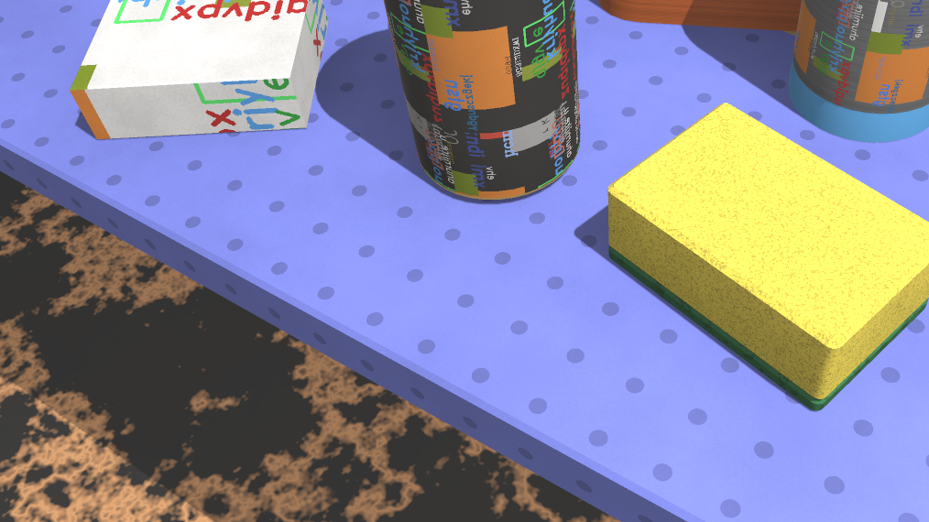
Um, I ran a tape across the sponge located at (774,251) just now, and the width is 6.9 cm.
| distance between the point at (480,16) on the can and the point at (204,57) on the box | 15 cm |
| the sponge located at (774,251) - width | 6.9 cm |
